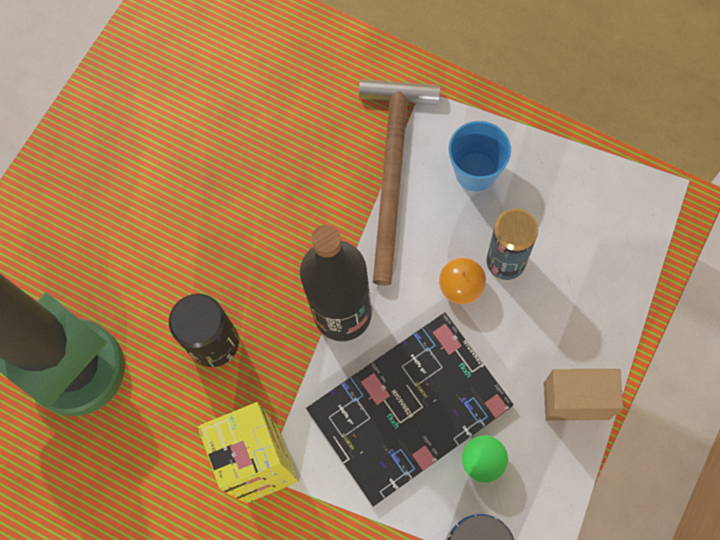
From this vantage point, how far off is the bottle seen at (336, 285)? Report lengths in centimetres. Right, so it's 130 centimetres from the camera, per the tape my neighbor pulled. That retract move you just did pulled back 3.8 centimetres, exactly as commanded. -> 130
